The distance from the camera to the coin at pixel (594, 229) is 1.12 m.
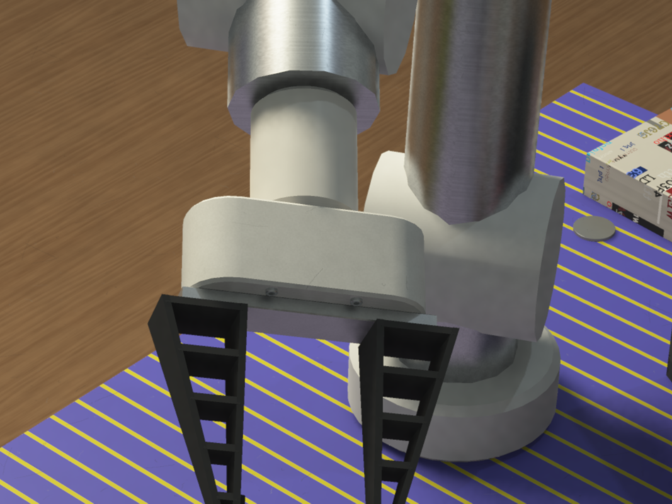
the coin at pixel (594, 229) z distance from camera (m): 1.12
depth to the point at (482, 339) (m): 0.97
